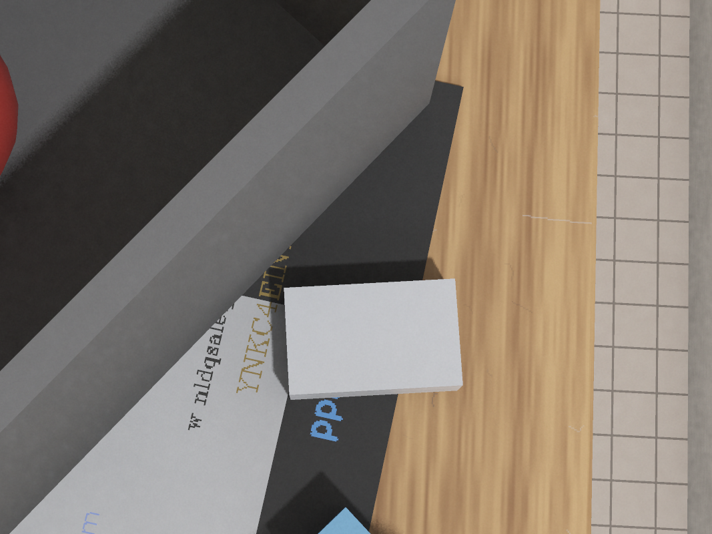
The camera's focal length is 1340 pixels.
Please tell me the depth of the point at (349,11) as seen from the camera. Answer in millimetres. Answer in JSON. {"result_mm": 412}
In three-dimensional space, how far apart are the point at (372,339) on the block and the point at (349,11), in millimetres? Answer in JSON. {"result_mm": 104}
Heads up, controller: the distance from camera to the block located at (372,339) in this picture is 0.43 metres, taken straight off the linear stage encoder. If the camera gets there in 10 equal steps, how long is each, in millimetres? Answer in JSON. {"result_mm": 43}
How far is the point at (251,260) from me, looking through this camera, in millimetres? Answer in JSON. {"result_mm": 417}
